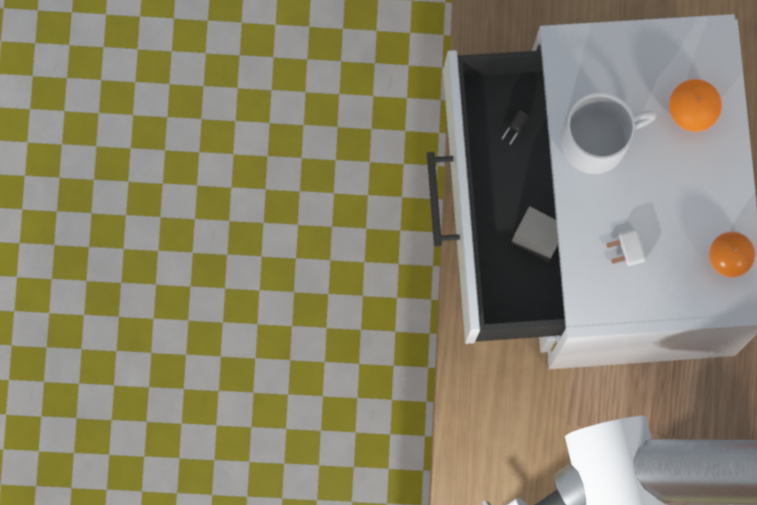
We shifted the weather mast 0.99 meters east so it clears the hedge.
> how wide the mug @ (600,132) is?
Probably around 0.09 meters.
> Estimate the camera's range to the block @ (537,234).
About 3.93 meters.
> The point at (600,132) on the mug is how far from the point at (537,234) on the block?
It's about 0.16 meters.
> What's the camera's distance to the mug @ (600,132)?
It's roughly 3.9 meters from the lens.
